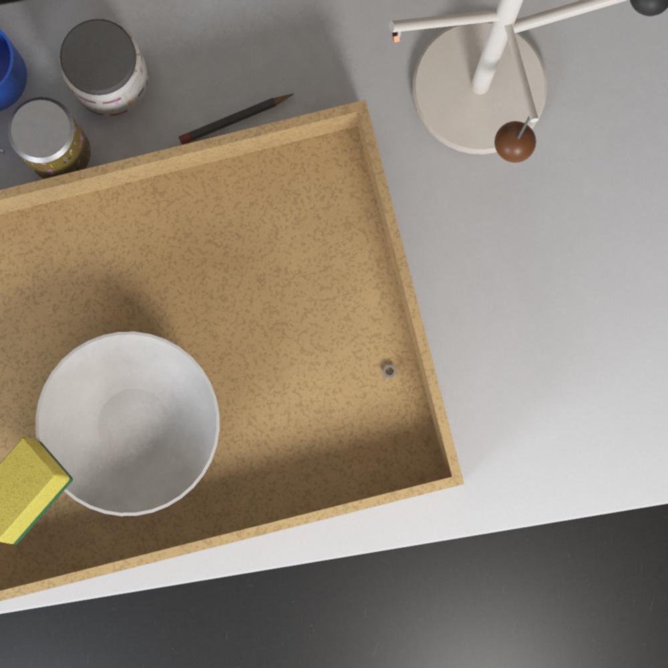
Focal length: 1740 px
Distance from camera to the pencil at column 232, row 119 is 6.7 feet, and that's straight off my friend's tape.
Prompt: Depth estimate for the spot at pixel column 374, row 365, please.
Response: 6.6 feet

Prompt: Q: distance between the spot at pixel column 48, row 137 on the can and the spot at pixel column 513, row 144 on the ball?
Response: 1.7 feet

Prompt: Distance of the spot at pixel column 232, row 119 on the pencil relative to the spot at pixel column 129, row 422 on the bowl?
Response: 1.2 feet

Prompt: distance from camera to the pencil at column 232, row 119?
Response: 6.7 feet

